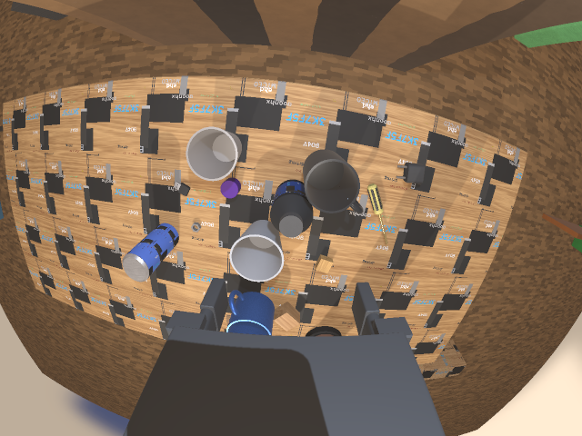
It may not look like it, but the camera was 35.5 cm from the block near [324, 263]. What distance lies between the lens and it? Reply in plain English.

You said it's 35.5 cm.

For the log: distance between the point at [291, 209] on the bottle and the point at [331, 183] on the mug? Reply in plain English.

9.5 cm

